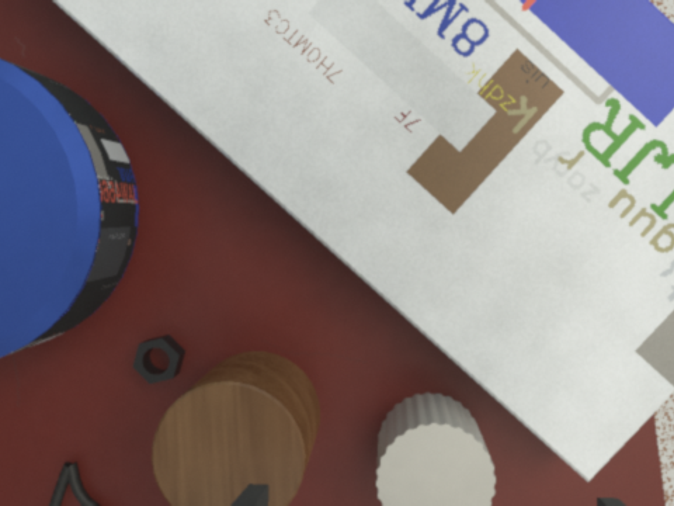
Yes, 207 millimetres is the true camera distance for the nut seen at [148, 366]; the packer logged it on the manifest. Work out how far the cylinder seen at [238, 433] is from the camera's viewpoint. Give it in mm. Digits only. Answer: 171
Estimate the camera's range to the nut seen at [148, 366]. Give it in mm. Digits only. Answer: 207
